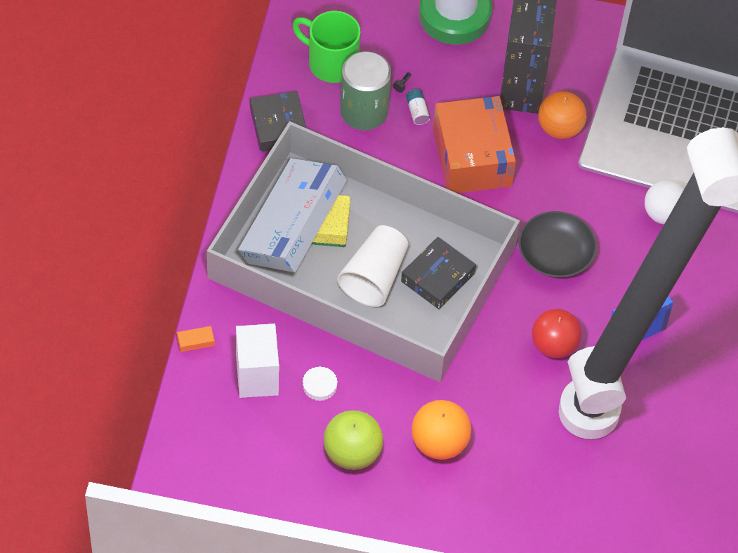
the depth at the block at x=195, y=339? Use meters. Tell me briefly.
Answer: The block at x=195, y=339 sits 3.57 m from the camera.
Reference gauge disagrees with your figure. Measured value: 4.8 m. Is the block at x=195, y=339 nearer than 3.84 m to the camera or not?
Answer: No
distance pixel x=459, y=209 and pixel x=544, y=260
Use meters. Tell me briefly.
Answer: Measured point to point, pixel x=459, y=209 and pixel x=544, y=260 are 0.2 m apart.
